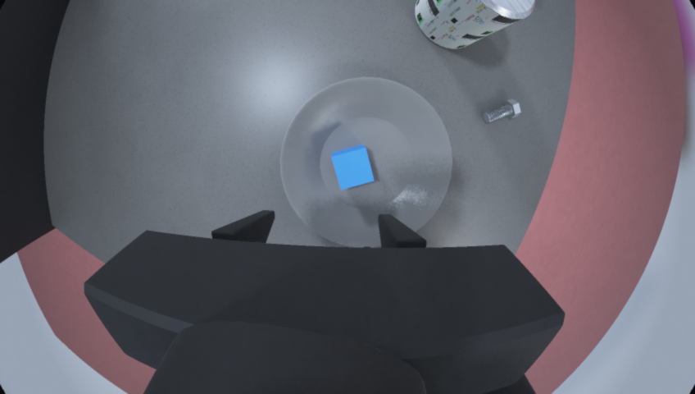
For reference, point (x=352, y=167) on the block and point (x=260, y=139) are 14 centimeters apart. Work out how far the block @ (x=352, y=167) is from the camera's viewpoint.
Approximately 29.3 centimeters.
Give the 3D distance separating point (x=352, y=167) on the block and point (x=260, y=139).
14 centimeters.
